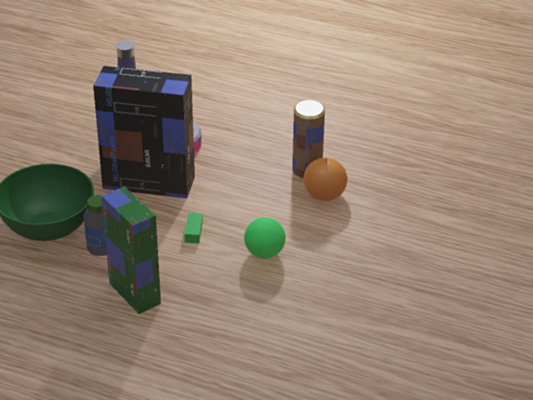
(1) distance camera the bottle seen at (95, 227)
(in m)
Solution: approximately 2.02 m
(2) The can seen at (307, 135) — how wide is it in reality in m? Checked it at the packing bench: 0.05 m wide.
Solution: 0.05 m
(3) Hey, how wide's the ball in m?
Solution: approximately 0.06 m
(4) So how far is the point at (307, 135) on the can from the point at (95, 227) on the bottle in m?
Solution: approximately 0.39 m
